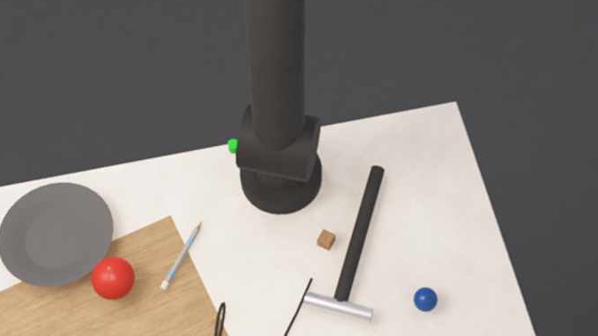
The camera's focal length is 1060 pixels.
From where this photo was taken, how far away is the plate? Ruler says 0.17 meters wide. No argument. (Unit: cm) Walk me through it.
Actual size ≈ 17.0 cm (as stated)
Edges: (13, 276), (96, 193)
Size in pixels = √((96 - 13)² + (276 - 193)²) = 117 px
Distance = focal length × actual size / size in pixels = 1060 × 17.0 / 117 = 154.0 cm
